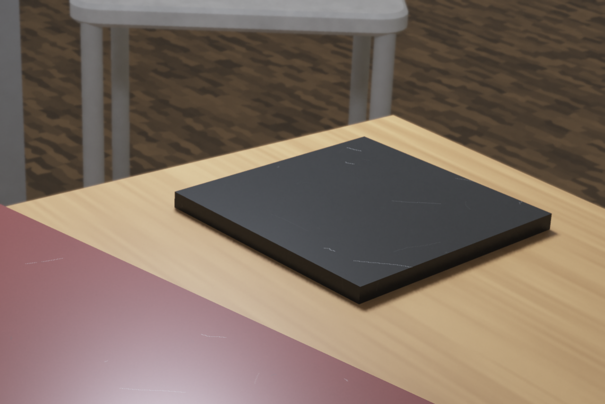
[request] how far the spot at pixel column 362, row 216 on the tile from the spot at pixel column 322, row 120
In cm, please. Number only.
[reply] 236.3
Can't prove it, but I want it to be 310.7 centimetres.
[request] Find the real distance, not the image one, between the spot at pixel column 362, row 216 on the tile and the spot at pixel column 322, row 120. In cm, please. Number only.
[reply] 236.3
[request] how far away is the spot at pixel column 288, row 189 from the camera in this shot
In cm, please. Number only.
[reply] 47.3
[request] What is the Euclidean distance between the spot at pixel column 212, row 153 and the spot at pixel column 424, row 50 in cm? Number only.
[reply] 81.8
